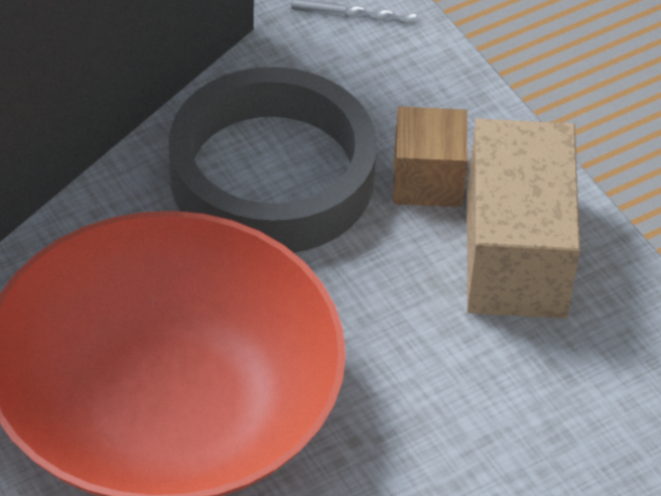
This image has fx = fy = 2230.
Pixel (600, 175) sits 1911 mm from the camera.
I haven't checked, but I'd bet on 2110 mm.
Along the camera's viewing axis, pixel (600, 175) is 1911 mm out.
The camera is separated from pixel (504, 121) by 1009 mm.
